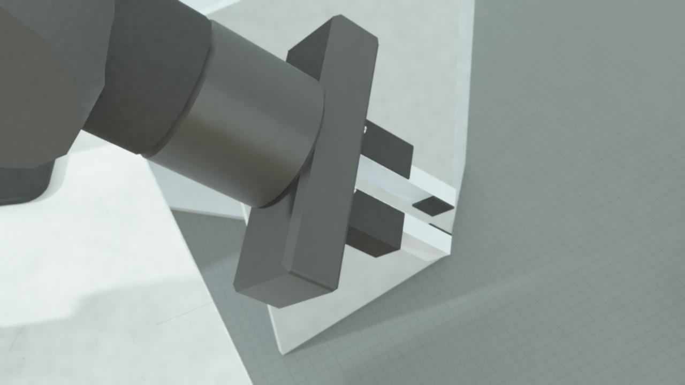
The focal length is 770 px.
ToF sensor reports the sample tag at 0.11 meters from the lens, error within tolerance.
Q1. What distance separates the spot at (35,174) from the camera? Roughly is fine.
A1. About 0.82 meters

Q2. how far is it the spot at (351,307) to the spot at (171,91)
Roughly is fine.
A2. About 1.33 meters

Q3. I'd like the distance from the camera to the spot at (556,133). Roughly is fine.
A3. About 1.94 meters

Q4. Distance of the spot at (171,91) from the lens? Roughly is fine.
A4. About 0.31 meters

